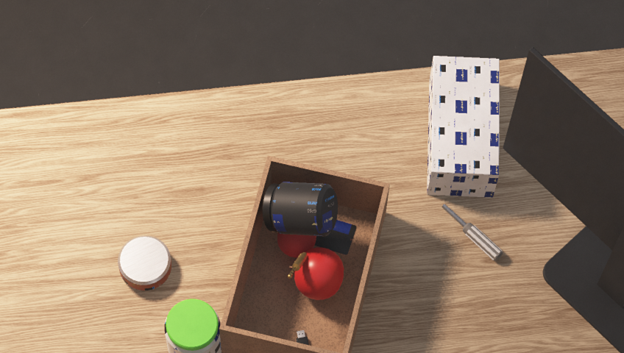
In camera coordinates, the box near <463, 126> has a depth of 297 centimetres.
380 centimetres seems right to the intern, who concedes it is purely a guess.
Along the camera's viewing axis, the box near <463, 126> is 297 centimetres out.
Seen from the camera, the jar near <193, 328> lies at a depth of 280 centimetres.
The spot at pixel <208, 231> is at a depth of 299 centimetres.
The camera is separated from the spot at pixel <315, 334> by 292 centimetres.
